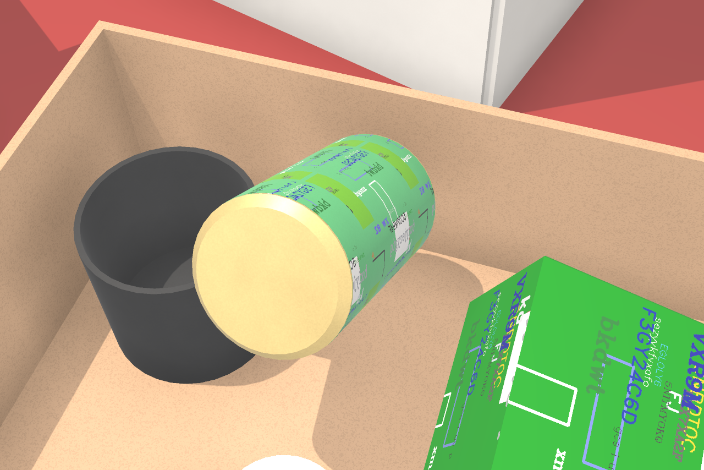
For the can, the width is 2.5 inches.
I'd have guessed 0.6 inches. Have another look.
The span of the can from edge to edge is 2.5 inches.
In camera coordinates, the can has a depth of 13.5 inches.
